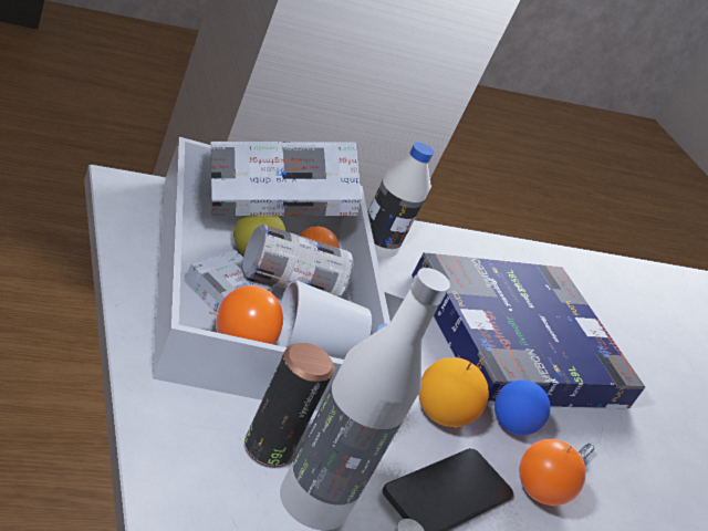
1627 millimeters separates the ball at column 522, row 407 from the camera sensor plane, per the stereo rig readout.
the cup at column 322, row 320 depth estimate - 1555 millimeters
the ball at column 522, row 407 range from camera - 1627 millimeters
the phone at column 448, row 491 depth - 1506 millimeters
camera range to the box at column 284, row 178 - 1717 millimeters
